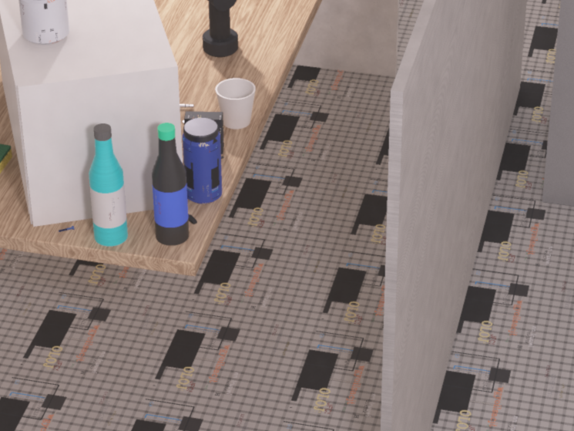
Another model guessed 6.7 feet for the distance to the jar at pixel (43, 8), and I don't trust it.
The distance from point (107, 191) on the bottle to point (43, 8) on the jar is 1.1 feet.
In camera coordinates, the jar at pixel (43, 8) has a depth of 10.3 feet.
